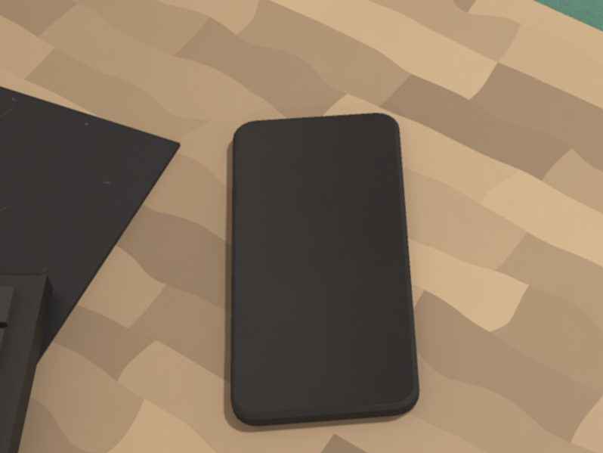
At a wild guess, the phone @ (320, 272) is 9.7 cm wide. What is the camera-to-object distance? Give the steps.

Real span ≈ 7.0 cm
Edges: (231, 275), (409, 262)
Span in the image = √((409 − 231)² + (275 − 262)²) = 178 px
Focal length ≈ 1430 px
Depth = focal length × real span ÷ span in the image = 1430 × 7.0 ÷ 178 = 56.2 cm
